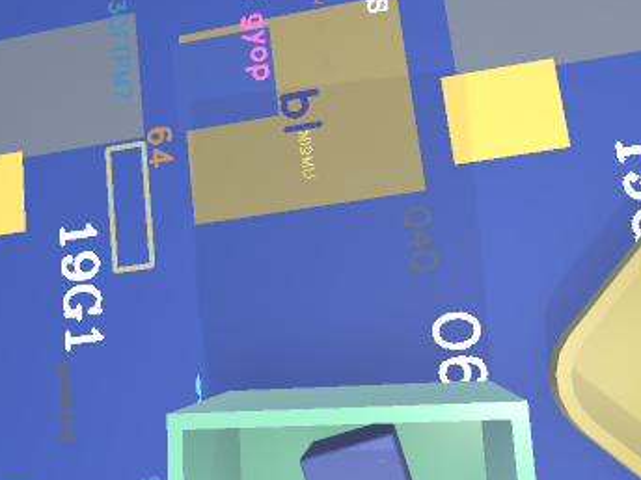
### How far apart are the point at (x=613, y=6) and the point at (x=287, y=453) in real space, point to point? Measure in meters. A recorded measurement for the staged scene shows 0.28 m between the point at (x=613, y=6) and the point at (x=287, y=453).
0.28

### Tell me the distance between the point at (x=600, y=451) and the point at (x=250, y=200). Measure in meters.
0.21

